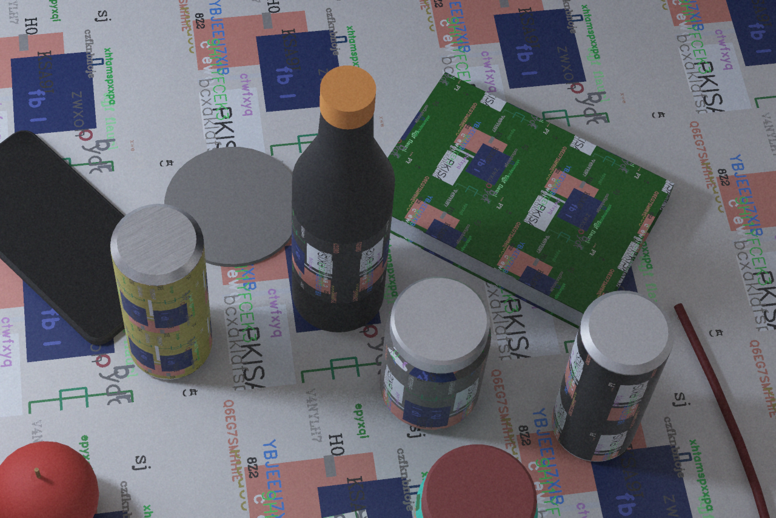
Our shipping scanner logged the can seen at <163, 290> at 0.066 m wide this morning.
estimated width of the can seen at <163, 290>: 0.066 m.
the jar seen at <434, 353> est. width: 0.079 m.
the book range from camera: 1.471 m.
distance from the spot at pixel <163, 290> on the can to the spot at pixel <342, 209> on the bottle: 0.142 m.
